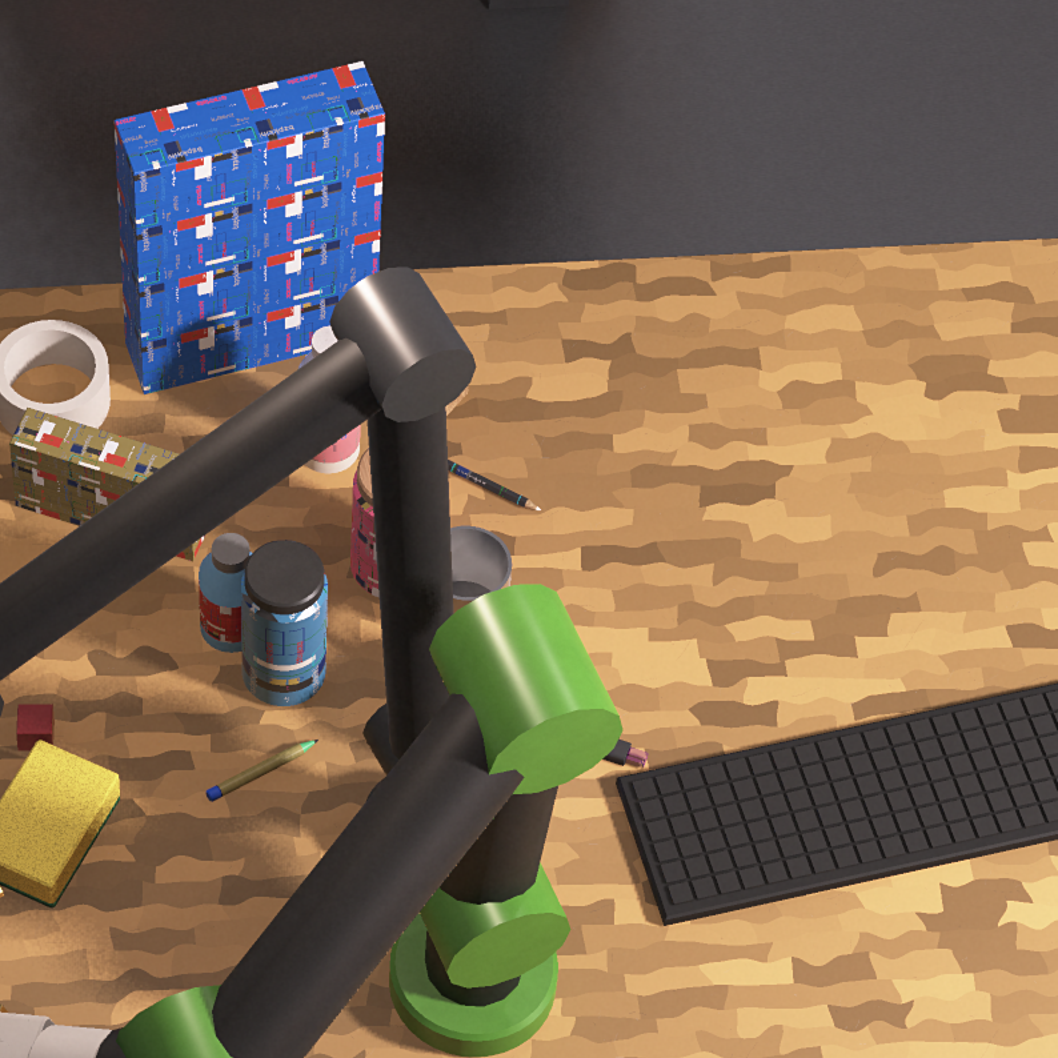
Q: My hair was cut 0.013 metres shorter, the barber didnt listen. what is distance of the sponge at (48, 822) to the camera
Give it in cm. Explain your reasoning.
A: Physical span ≈ 7.9 cm
Endpoints: (3, 796), (90, 848)
Apparent span = √((90 − 3)² + (848 − 796)²) = 101 px
Focal length ≈ 3880 px
Distance from the camera = focal length × physical span / apparent span = 3880 × 7.9 / 101 = 303.5 cm
